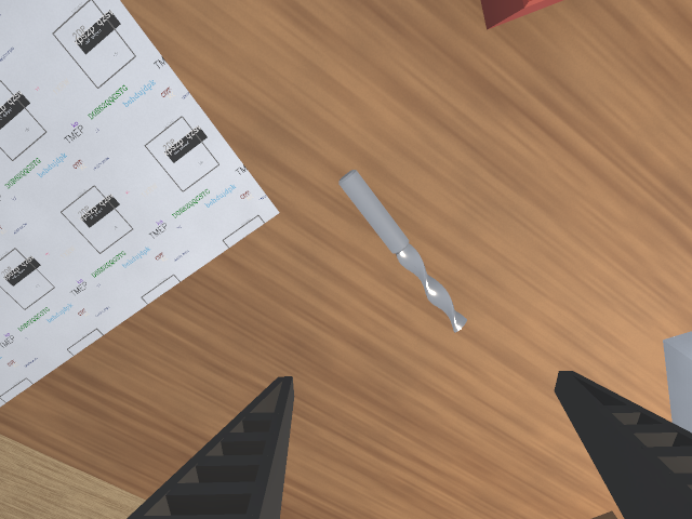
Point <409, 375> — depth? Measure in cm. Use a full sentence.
The scene depth at point <409, 375> is 23.5 centimeters.
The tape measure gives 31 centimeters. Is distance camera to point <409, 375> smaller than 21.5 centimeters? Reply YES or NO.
NO
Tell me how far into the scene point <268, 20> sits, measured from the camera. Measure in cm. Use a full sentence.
Point <268, 20> has a depth from the camera of 22.9 centimeters.
